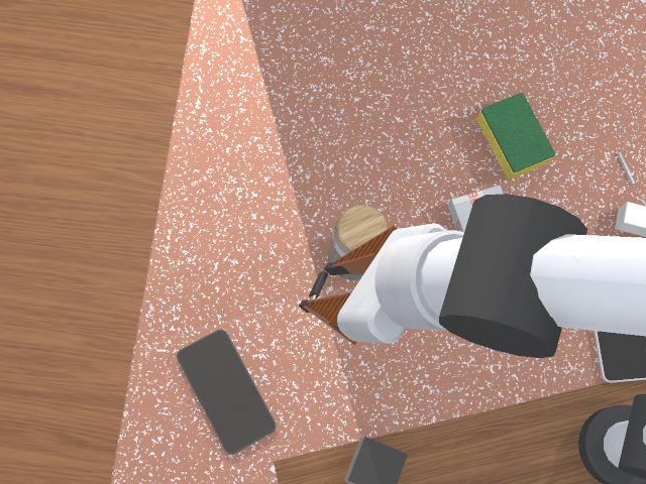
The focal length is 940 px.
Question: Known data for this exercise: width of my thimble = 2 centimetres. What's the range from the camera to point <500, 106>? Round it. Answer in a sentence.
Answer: The distance from the camera to point <500, 106> is 130 centimetres.

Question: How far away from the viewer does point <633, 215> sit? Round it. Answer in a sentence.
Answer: In camera coordinates, point <633, 215> has a depth of 127 centimetres.

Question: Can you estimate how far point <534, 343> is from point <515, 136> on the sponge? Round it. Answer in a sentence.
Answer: The vector from point <515, 136> on the sponge to point <534, 343> has a length of 73 centimetres.

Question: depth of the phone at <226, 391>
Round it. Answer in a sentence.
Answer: Relative to the camera, the phone at <226, 391> sits at a depth of 120 centimetres.

